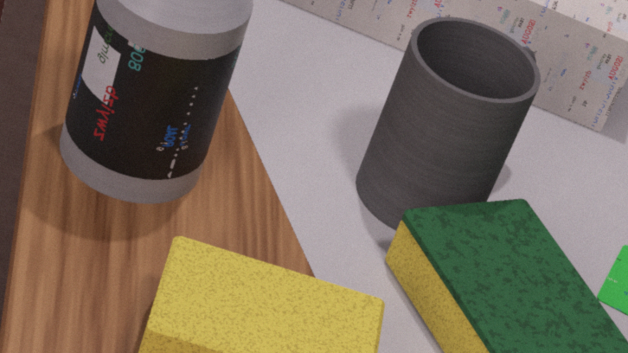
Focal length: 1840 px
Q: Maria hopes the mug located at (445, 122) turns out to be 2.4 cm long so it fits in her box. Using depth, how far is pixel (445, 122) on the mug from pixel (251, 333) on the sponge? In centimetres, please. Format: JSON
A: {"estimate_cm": 16.1}
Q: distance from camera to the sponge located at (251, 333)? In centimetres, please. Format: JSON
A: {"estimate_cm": 76.9}
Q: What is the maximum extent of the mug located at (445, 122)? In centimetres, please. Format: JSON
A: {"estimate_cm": 9.7}
